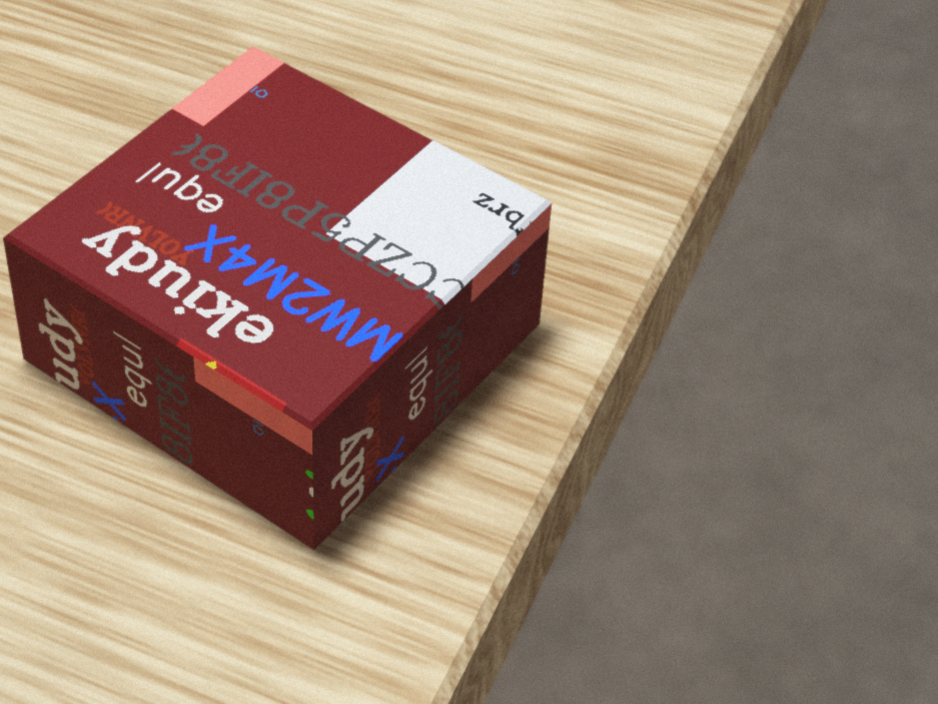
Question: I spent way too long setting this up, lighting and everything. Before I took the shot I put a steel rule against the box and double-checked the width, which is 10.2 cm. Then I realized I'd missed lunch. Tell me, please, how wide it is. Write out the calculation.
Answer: Real size = 10.2 cm (from the question)
So the width is 10.2 cm.
